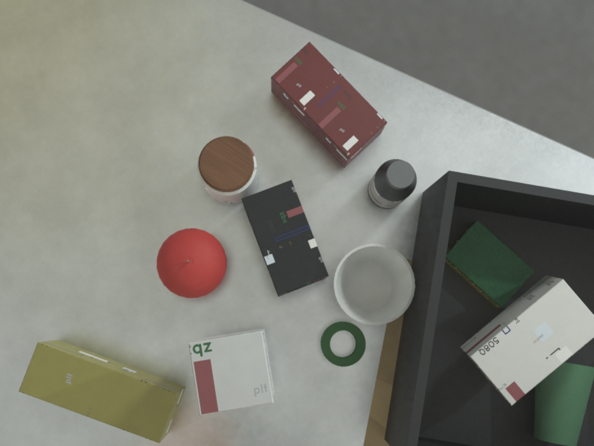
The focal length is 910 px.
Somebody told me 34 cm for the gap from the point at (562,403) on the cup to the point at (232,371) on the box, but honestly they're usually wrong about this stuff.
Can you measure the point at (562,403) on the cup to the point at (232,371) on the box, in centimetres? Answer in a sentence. A string stretched from the point at (562,403) on the cup to the point at (232,371) on the box would measure 39.1 cm.
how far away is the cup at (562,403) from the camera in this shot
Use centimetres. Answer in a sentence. The distance from the camera to the cup at (562,403) is 102.1 cm.
